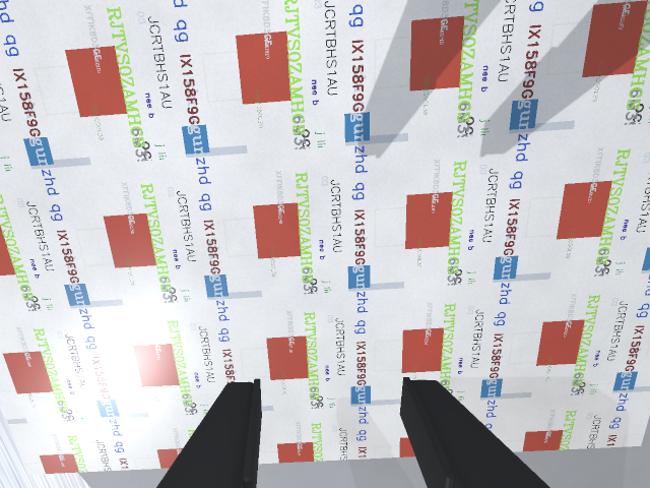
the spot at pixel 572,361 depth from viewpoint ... 184 mm
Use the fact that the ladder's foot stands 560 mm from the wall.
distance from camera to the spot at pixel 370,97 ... 139 mm
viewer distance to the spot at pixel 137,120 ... 134 mm
